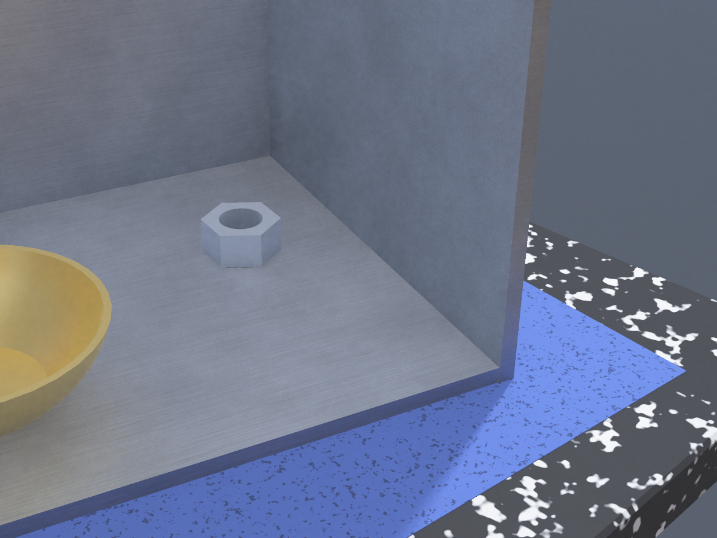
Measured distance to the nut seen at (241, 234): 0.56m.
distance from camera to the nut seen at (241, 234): 0.56m
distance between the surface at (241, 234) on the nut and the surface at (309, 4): 0.11m
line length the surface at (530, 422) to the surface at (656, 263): 2.01m
